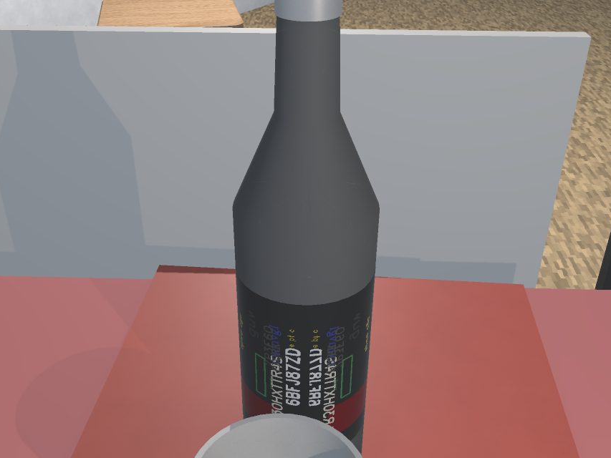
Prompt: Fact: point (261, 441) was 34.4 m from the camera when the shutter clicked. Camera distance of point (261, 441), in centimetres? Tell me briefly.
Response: Roughly 34.4 centimetres. The 34.4 m figure must have the wrong number or unit.

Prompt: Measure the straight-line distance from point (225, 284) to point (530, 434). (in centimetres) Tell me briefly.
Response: I'd say 28 centimetres.

